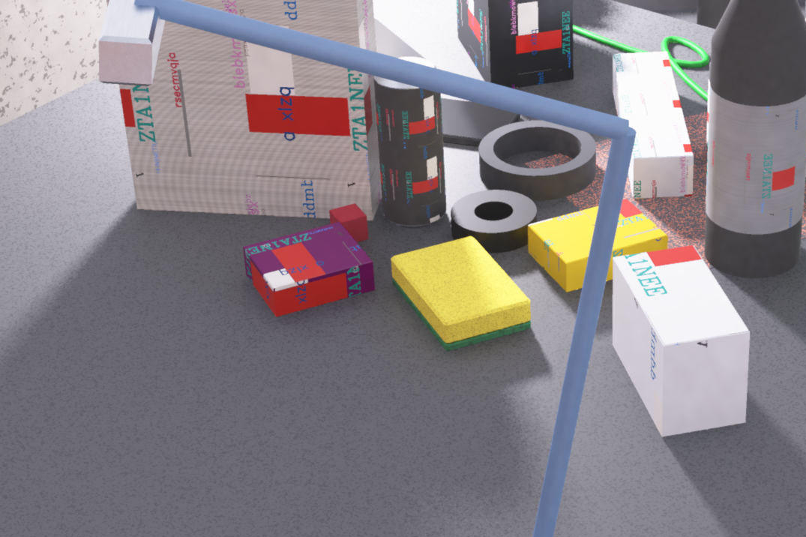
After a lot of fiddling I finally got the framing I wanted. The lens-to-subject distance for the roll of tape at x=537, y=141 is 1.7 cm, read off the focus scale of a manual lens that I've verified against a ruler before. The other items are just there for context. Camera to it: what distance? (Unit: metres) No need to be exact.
I think there's been a mix-up: it looks like 1.7 m, not 1.7 cm.
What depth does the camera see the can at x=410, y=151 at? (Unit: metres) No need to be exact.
1.6 m
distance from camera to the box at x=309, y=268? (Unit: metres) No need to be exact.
1.5 m
